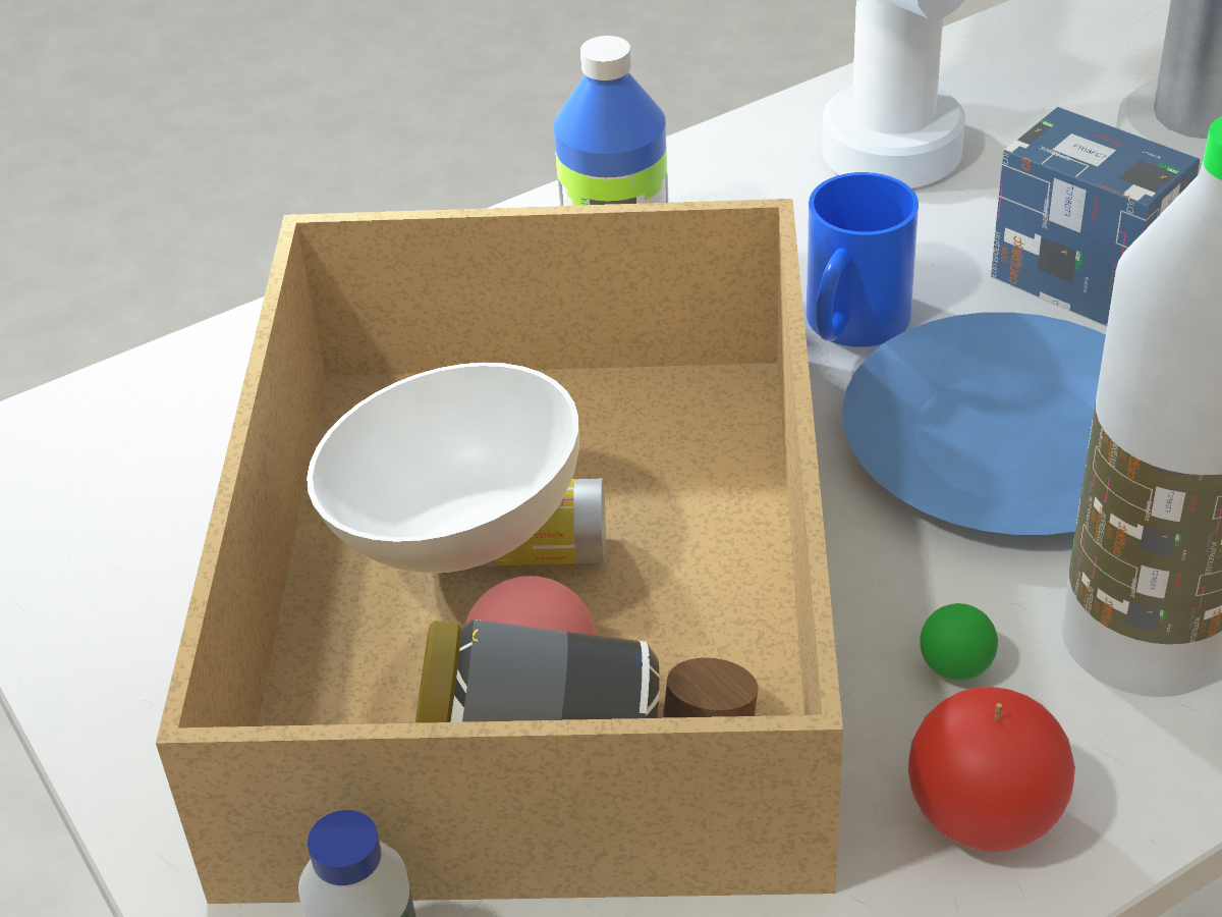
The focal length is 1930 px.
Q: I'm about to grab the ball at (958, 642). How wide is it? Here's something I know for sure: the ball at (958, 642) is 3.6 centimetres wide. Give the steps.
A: True span: about 3.6 cm, as given
So the width is 3.6 cm.
